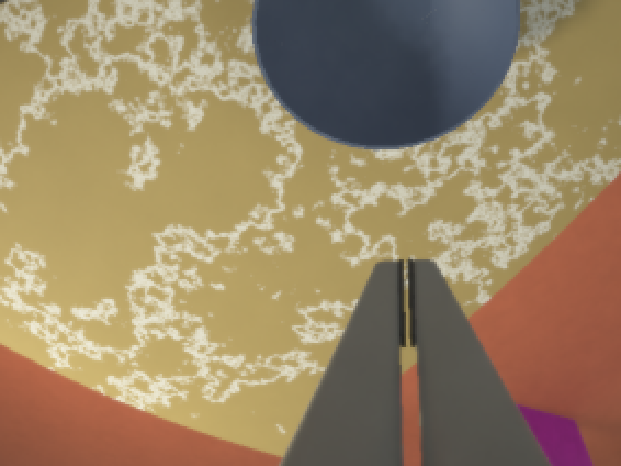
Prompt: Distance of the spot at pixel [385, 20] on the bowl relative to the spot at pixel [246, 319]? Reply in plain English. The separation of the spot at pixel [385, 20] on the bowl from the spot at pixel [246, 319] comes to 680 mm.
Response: Between the spot at pixel [385, 20] on the bowl and the spot at pixel [246, 319], the distance is 680 mm.

